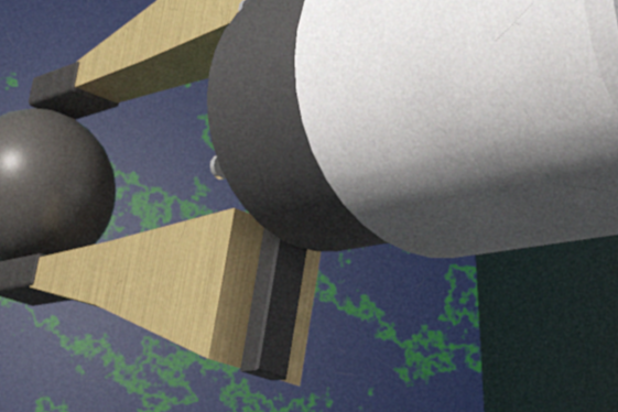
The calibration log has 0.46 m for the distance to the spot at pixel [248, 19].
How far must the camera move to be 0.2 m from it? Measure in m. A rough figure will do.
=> 0.26 m
